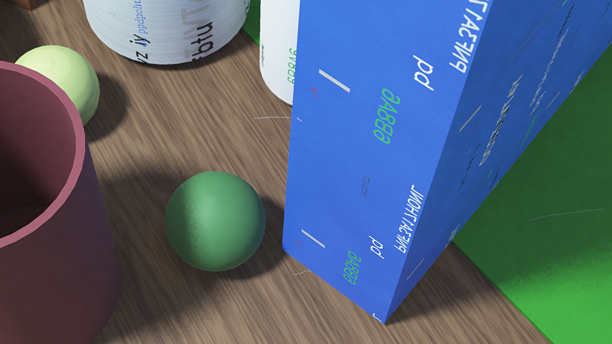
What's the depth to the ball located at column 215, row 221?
36.5 cm
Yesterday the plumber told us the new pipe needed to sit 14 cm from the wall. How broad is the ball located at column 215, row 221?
3.9 cm
